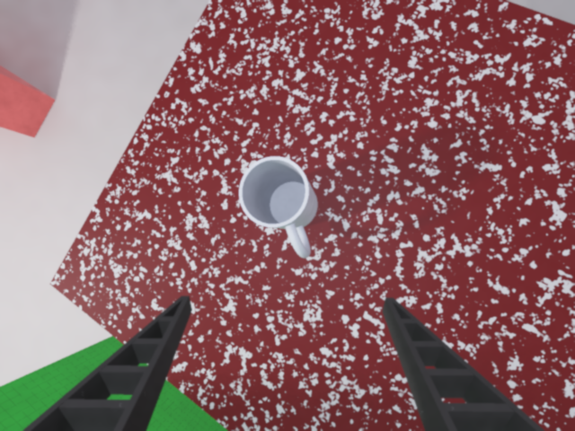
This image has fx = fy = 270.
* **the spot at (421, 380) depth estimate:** 0.089 metres
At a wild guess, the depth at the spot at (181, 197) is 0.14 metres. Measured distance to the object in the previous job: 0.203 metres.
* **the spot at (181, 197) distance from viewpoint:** 0.394 metres
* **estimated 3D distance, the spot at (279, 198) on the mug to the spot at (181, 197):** 0.147 metres
